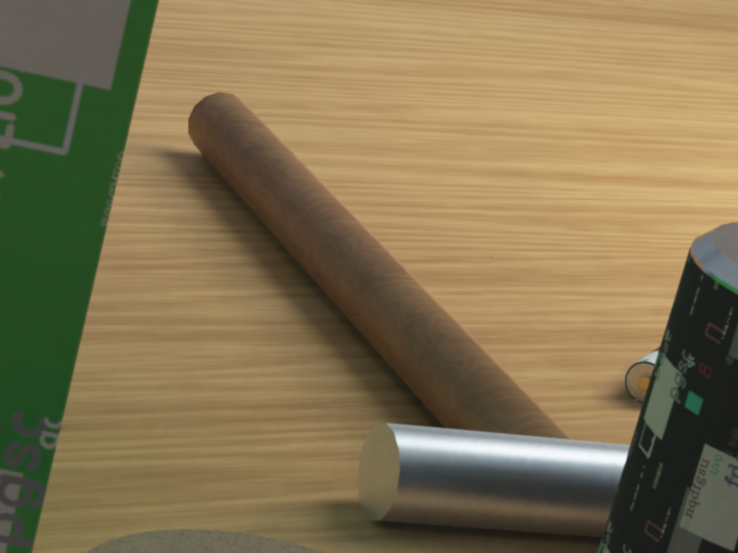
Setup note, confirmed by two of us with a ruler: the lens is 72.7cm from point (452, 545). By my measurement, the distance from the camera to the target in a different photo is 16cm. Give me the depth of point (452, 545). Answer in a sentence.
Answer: The camera is separated from point (452, 545) by 72.7cm.
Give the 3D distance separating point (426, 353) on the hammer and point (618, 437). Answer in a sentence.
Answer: The 3D distance between point (426, 353) on the hammer and point (618, 437) comes to 7.3cm.
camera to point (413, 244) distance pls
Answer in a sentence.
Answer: Point (413, 244) sits 98cm from the camera.
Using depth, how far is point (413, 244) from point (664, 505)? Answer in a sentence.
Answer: Point (413, 244) and point (664, 505) are 33.2cm apart.
